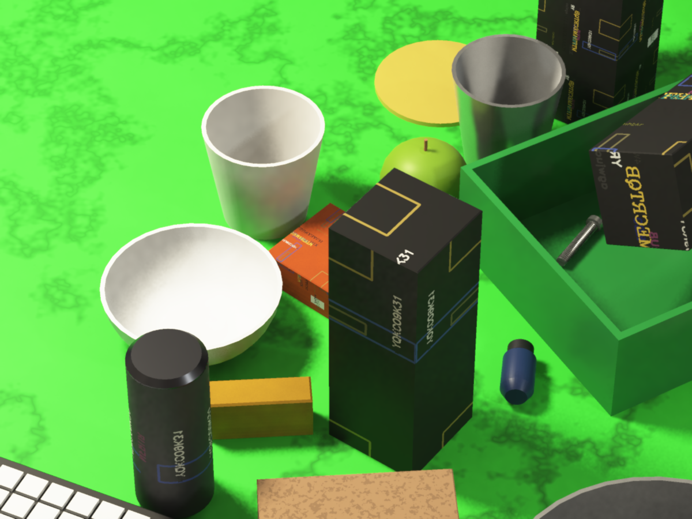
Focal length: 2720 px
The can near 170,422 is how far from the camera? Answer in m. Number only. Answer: 1.73
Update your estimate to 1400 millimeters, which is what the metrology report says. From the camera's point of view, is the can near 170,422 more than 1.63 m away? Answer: no
